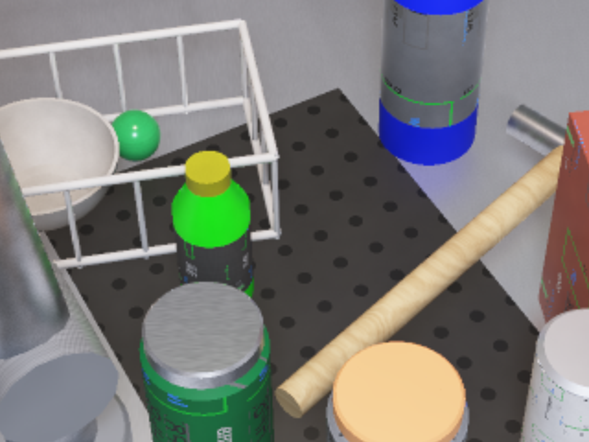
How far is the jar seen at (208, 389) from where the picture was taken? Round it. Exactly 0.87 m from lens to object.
0.87 m.
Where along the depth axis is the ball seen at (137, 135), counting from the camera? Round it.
1.13 m.
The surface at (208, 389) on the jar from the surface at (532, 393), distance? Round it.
0.2 m.
